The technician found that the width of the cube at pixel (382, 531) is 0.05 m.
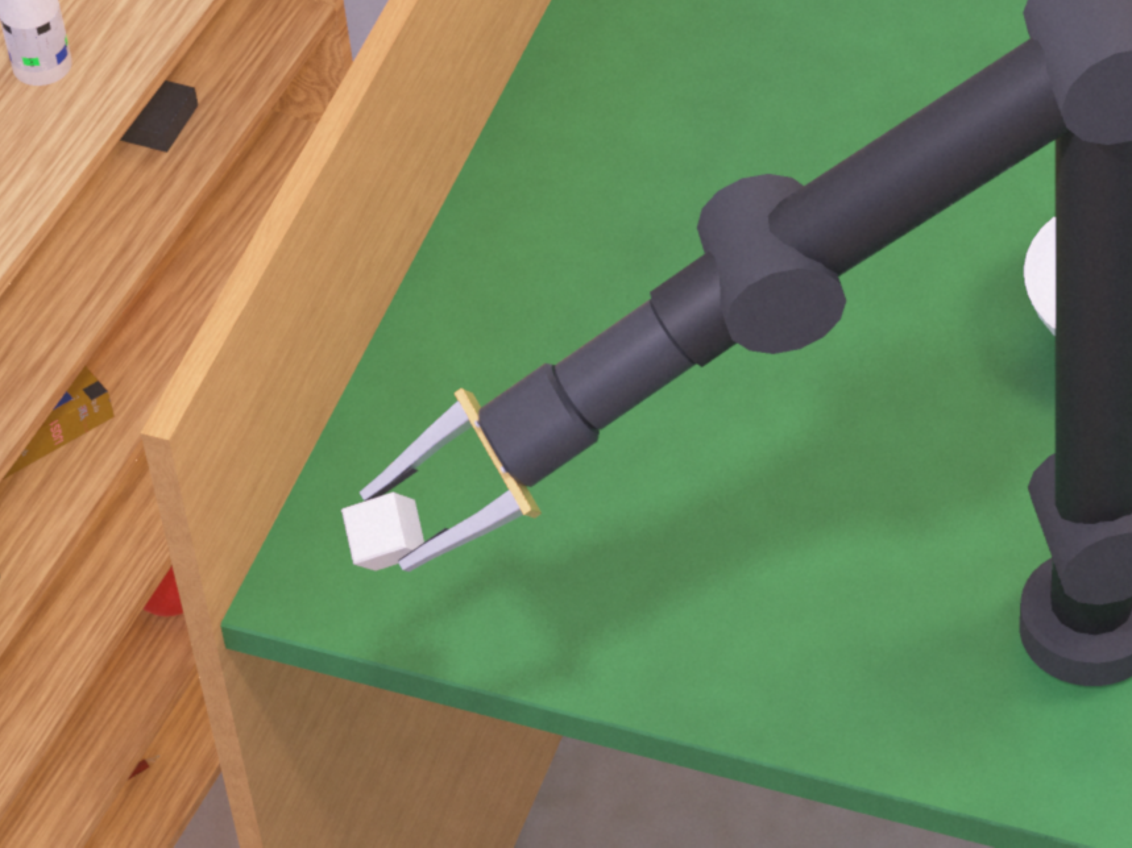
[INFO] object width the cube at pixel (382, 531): 0.05 m
